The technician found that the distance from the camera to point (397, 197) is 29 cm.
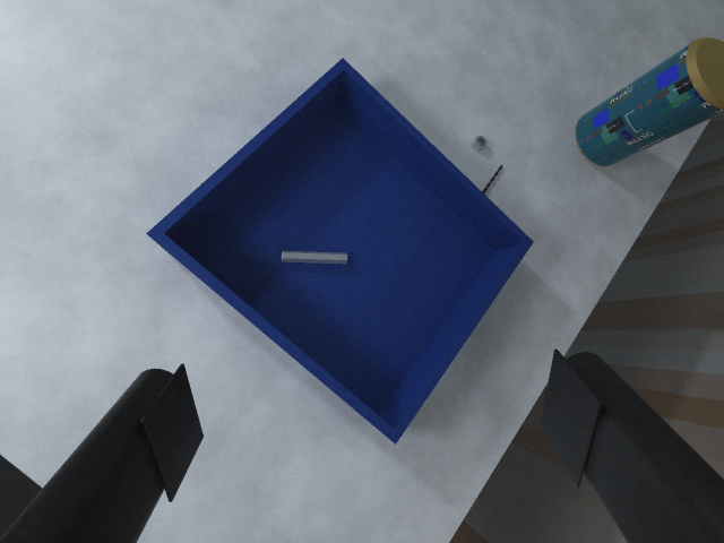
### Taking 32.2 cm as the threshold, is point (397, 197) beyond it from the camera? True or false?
false

